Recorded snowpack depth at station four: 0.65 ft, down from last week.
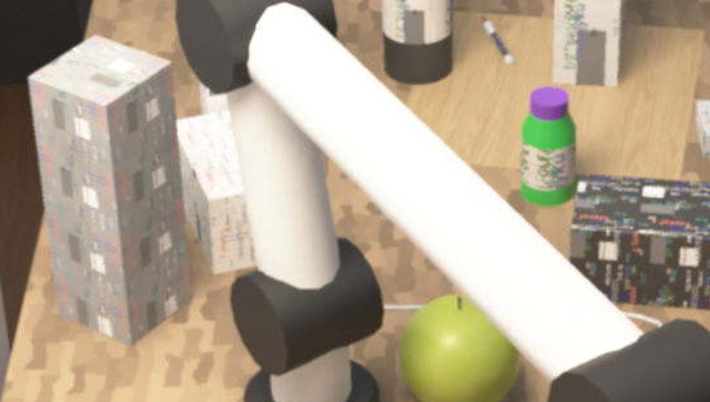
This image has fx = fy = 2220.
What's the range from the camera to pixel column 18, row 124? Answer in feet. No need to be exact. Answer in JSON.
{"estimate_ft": 11}
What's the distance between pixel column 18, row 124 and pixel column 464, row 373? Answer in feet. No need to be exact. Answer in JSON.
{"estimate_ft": 6}
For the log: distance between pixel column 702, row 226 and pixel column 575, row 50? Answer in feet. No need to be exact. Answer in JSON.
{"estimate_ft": 1}
